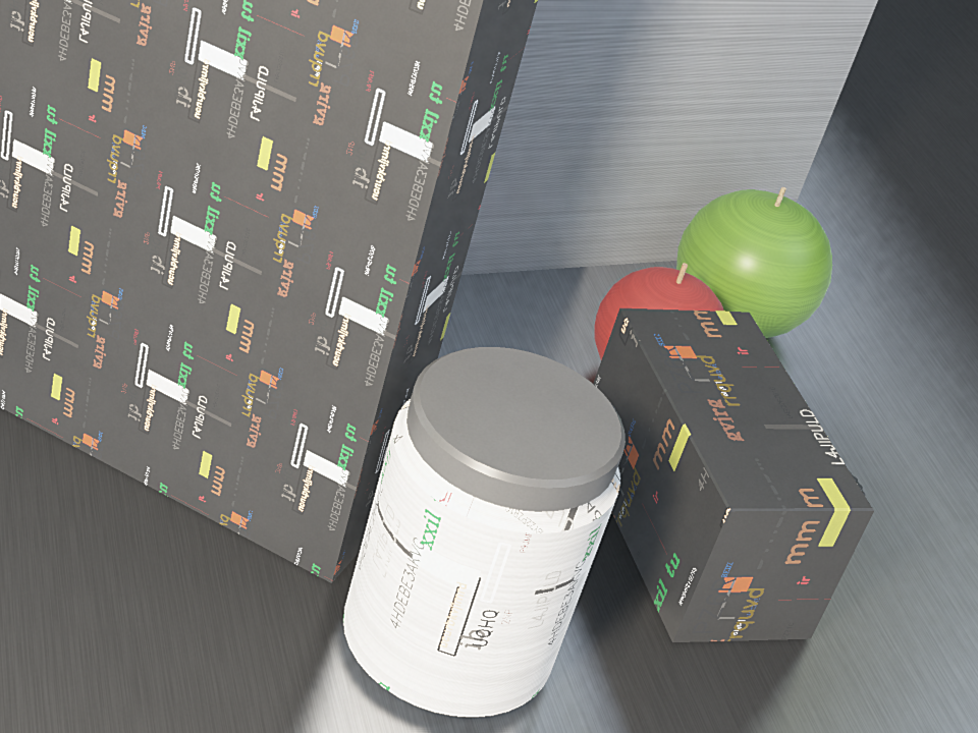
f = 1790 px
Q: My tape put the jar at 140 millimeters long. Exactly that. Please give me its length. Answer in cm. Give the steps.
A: Actual size = 14.0 cm, as given
So the length is 14.0 cm.
